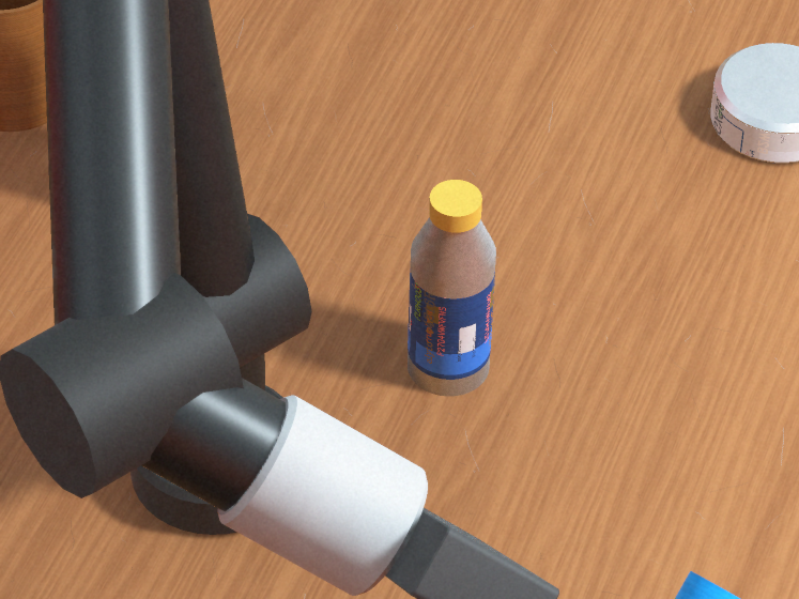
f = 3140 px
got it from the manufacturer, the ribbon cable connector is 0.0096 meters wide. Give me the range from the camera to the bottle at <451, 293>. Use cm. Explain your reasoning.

True span ≈ 4.8 cm
Opposite edges: (410, 285), (493, 290)
Span in pixels = sqrt((493 - 410)^2 + (290 - 285)^2) = 83 px
Distance from the camera = focal length * true span / span in pixels = 3140 * 4.8 / 83 = 181.6 cm
